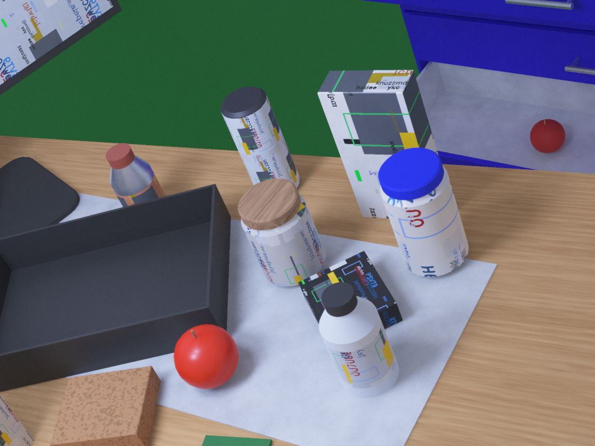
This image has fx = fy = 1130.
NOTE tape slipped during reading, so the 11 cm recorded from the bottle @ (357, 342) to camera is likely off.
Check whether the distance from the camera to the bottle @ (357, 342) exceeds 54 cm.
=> yes
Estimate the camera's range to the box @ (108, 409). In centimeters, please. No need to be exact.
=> about 112 cm
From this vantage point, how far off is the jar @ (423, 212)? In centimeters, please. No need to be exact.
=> about 108 cm
